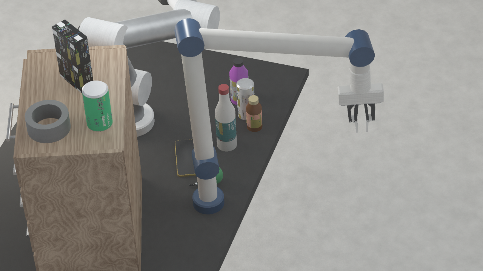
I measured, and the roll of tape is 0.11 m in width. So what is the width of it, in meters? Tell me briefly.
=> 0.11 m wide.
